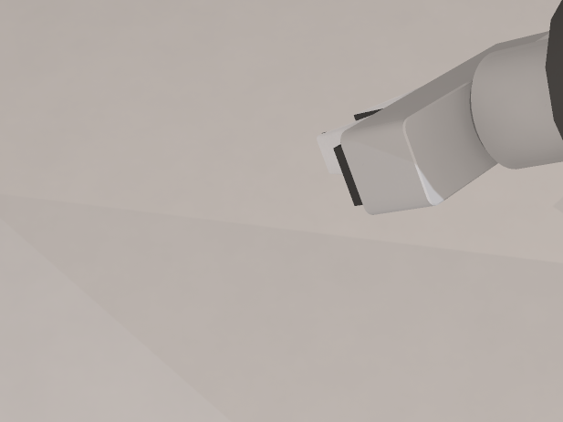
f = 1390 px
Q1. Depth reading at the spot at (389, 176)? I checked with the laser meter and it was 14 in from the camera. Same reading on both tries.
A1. 14 in

